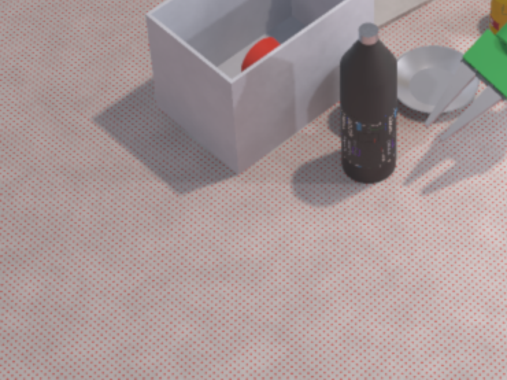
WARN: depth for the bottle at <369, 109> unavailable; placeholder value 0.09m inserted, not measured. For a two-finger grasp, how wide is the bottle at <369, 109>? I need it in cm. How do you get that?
Distance from the camera ≈ 295.9 cm
Opposite edges: (340, 102), (396, 102)
Span in pixels = 396 - 340 = 56 px
Focal length ≈ 1940 px
Physical span = distance from the camera × span in pixels / focal length = 295.9 × 56 / 1940 = 8.5 cm
